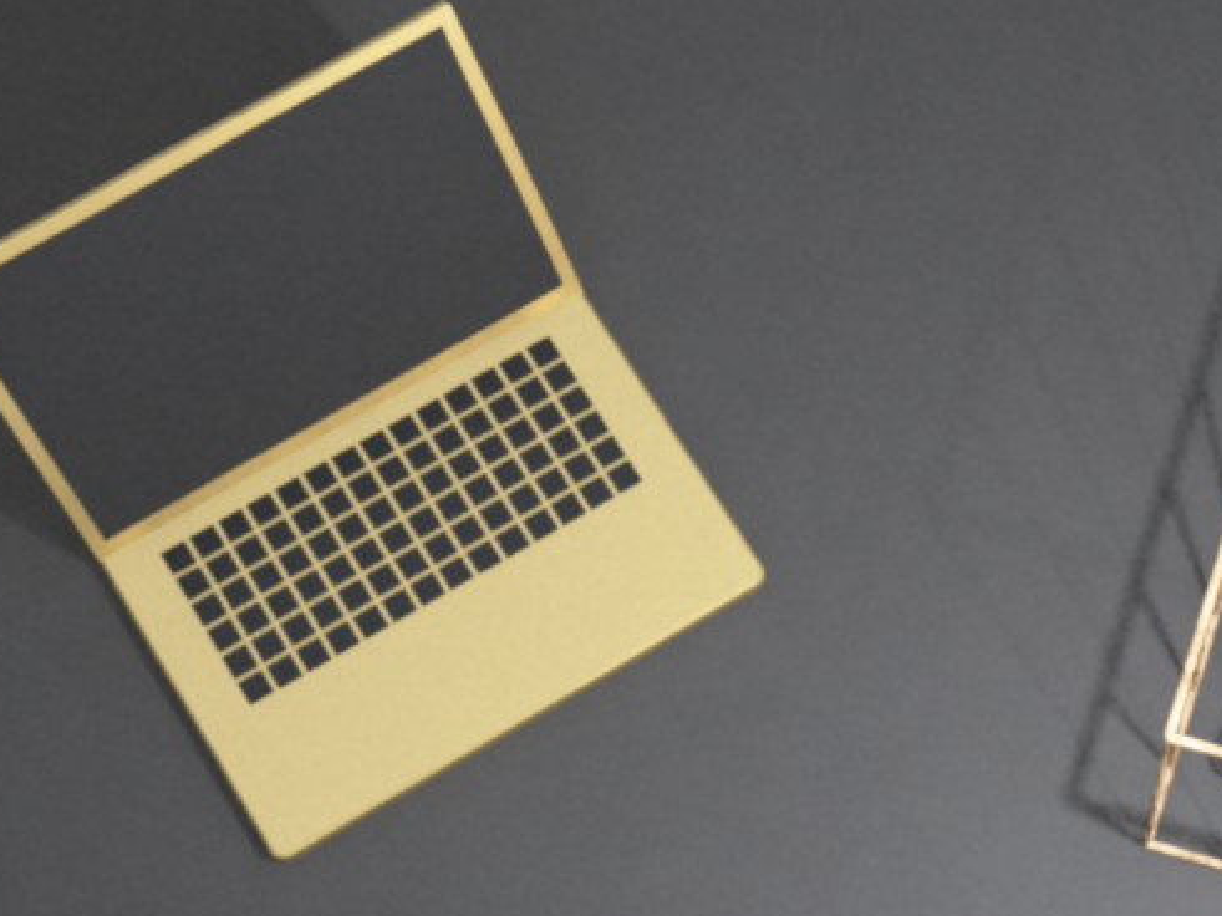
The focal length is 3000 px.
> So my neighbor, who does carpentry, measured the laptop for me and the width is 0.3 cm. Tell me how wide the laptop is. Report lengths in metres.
That 0.3 cm doesn't fit this picture. I'd estimate 0.3 m.
